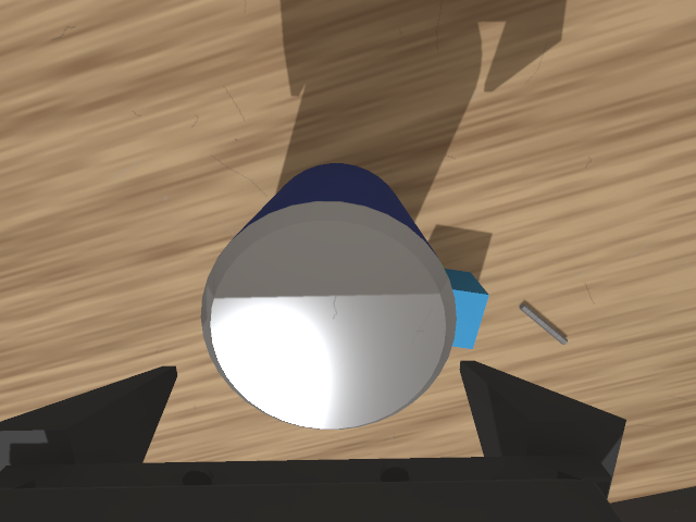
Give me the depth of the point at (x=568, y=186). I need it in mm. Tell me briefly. Roughly 208 mm.
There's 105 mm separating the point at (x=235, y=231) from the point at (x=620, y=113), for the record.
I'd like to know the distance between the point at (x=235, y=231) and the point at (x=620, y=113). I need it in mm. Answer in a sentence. No need to estimate: it's 105 mm.
